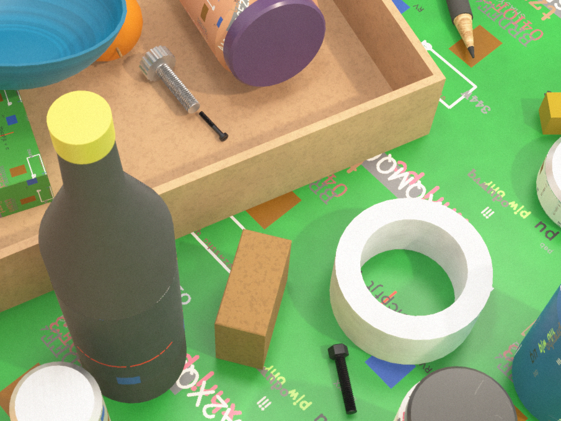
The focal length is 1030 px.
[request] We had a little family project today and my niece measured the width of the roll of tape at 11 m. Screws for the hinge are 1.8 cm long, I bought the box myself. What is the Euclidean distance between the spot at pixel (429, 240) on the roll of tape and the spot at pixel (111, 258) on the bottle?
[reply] I'd say 29.9 cm.
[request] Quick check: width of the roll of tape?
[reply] 11 m can't be right. It looks like about 10.9 cm.
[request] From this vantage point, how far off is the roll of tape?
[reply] Its depth is about 76 cm.
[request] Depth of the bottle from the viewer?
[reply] Somewhere near 54.5 cm.
